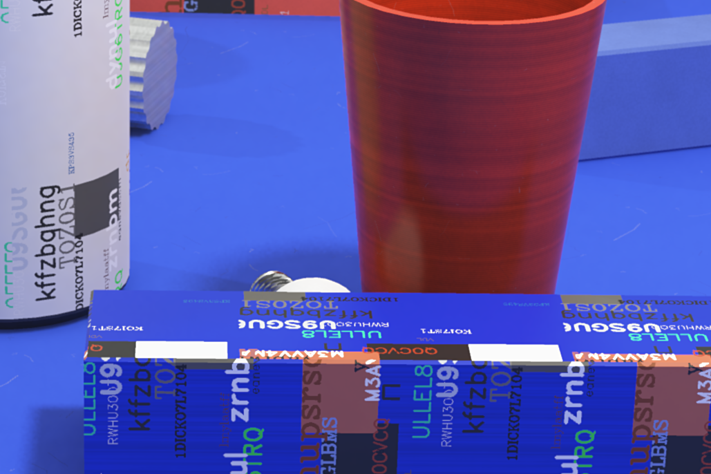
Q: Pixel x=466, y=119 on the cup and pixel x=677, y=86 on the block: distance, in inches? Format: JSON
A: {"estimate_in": 9}
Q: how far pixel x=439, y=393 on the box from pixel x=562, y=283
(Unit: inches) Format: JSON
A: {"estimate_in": 6.1}
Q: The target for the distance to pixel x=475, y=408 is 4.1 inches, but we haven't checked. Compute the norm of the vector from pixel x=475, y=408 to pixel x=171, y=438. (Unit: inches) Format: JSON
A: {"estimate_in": 3}
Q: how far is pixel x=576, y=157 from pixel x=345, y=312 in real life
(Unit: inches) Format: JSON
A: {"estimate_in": 3.6}
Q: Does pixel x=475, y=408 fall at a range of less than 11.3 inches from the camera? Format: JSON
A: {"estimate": false}
